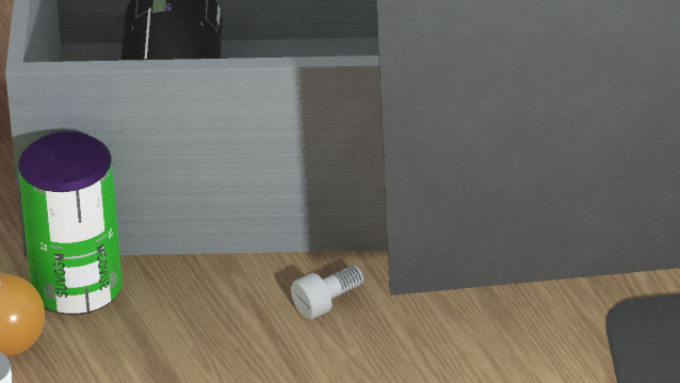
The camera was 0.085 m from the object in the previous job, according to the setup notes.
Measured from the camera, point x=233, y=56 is 4 m away.
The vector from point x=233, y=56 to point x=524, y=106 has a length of 0.5 m.
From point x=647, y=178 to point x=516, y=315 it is 0.2 m.
